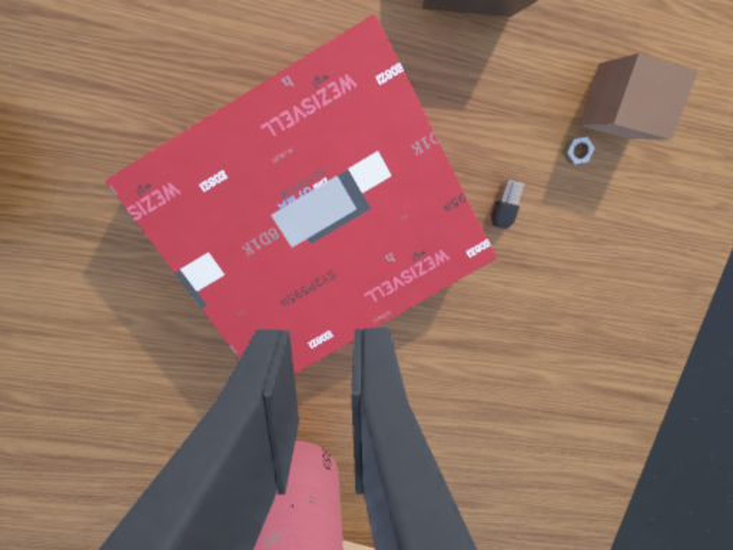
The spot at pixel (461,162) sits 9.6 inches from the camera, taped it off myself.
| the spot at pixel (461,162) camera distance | 9.6 inches |
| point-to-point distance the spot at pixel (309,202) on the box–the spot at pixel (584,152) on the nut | 5.8 inches |
